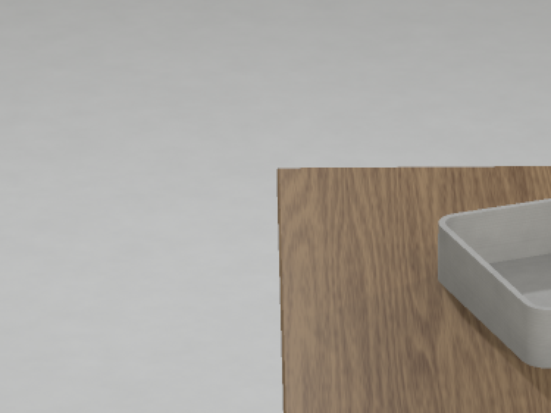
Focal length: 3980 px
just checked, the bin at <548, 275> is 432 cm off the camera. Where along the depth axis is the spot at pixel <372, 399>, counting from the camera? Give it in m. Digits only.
4.04

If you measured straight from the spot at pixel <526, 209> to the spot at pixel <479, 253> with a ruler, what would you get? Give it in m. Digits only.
0.07

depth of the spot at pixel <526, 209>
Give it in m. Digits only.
4.34

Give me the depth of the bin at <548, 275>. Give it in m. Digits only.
4.32

